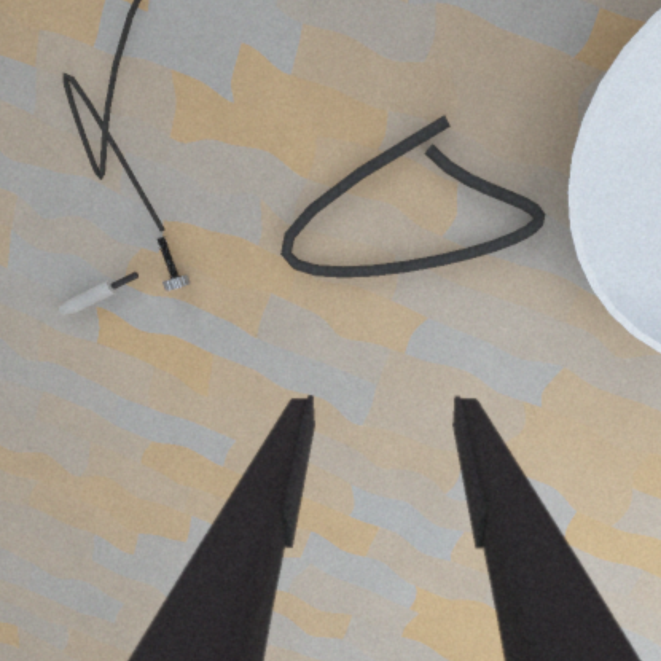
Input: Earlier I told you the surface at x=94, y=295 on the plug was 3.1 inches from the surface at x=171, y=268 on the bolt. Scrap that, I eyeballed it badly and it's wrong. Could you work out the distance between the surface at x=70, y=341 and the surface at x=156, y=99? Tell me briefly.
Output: Close to 6.1 inches.
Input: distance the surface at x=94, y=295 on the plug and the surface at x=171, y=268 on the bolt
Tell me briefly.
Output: Around 2.1 inches, point to point.
